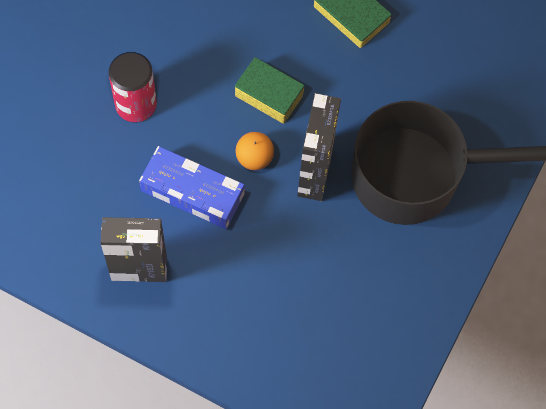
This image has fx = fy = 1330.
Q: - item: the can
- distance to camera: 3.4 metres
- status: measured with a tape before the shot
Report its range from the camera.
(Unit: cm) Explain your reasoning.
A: Distance ≈ 340.0 cm (given)
So the depth is 340.0 cm.
